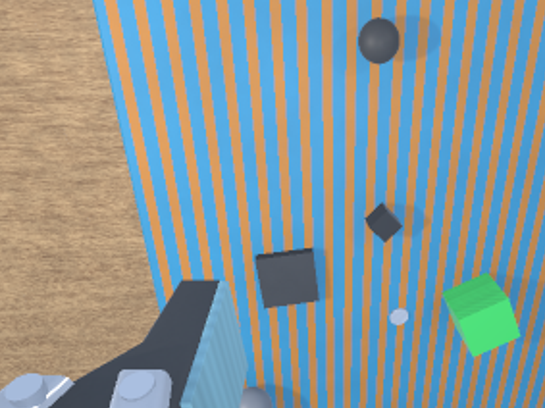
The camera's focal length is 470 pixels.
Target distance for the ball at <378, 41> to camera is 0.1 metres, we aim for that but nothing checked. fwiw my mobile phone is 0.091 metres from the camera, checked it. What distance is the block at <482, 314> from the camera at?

0.388 metres

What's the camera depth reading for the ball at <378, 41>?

0.332 metres

